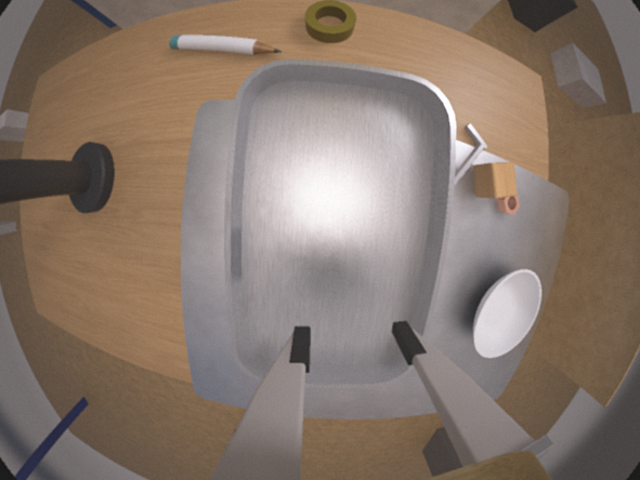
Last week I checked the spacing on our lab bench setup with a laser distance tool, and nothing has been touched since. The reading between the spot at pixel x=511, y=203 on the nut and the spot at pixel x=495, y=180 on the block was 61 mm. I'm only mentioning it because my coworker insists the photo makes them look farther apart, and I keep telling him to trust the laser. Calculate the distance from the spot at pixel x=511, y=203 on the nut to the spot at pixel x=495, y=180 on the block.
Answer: 61 mm
